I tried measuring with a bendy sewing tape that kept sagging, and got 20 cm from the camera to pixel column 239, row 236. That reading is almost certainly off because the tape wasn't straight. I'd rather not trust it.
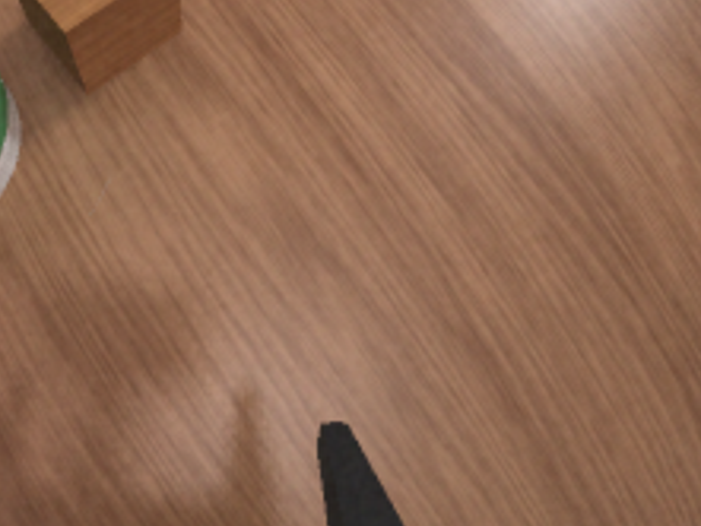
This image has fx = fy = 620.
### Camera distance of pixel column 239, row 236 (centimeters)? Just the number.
18.7

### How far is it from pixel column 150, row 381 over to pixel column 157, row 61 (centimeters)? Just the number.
10.5

